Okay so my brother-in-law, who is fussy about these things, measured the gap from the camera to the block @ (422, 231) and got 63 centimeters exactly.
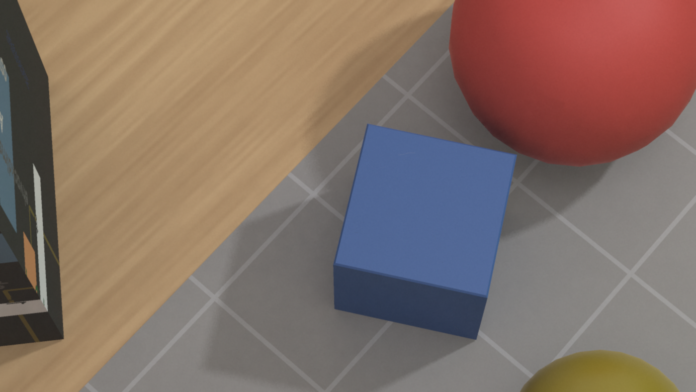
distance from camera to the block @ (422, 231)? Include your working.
Distance = 63.0 cm, as given
No estimate is needed, so the answer is 63.0 cm.
